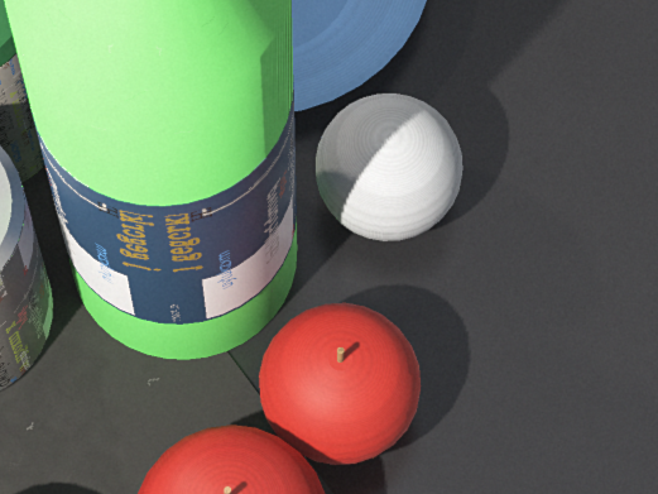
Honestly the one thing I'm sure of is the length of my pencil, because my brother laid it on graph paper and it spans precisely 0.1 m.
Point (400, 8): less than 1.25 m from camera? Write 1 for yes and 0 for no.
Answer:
1
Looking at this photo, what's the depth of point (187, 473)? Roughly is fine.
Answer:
About 0.92 m
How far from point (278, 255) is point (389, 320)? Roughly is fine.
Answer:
About 0.07 m
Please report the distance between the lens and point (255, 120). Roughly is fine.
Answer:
About 0.82 m
